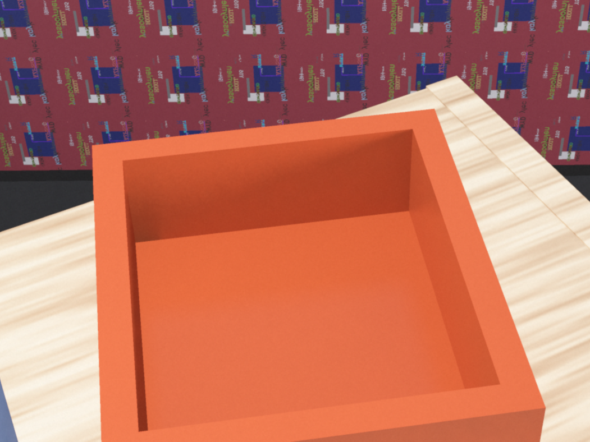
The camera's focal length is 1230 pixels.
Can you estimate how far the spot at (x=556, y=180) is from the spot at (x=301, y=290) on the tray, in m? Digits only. 0.078
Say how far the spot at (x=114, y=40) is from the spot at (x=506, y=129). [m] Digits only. 0.547
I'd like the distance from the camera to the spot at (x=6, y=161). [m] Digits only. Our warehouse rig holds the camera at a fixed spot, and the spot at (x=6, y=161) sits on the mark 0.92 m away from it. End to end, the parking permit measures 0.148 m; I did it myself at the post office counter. 0.92
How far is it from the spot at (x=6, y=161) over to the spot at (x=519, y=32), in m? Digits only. 0.386
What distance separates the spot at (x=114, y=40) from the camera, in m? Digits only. 0.845
